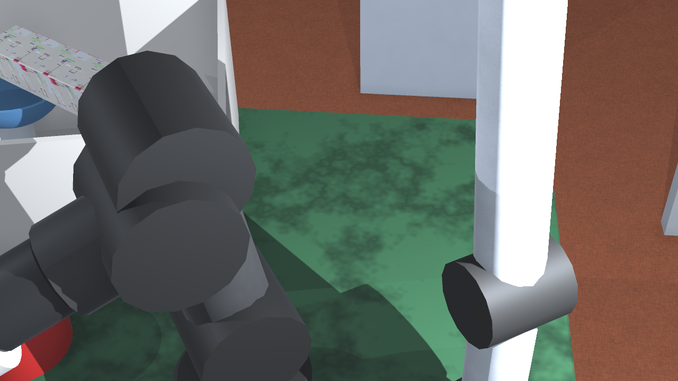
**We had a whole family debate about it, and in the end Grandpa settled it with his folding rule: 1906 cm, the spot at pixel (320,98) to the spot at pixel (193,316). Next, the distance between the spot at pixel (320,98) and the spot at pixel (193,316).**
That 1906 cm doesn't fit this picture. I'd estimate 1906 mm.

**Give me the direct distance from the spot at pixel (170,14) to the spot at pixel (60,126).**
195 mm

